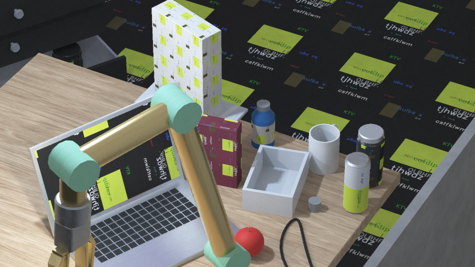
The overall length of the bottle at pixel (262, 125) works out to 0.1 metres.
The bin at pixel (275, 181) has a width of 0.12 metres.
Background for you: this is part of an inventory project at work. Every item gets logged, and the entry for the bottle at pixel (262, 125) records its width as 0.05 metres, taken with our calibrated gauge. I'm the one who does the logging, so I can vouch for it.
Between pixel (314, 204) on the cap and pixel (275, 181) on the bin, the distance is 0.13 metres.
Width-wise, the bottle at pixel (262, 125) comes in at 0.05 metres.
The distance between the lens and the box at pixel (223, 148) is 3.67 metres.
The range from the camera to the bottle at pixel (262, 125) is 3.79 metres.
